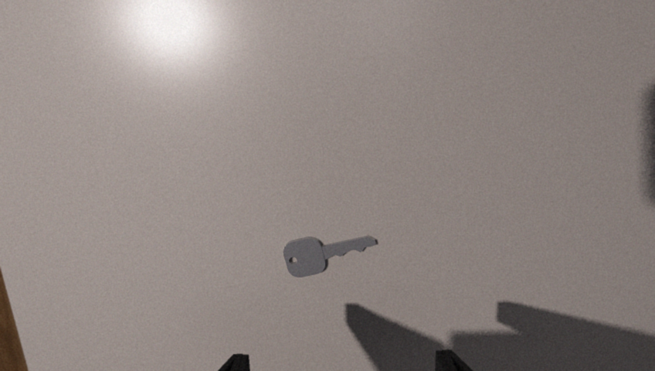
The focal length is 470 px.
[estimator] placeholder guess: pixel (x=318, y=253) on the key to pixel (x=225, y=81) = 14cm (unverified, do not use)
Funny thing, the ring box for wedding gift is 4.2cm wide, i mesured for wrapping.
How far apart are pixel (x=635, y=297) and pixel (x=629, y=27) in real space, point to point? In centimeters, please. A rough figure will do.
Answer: approximately 13cm
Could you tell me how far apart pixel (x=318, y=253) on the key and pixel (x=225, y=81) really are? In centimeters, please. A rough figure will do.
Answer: approximately 9cm
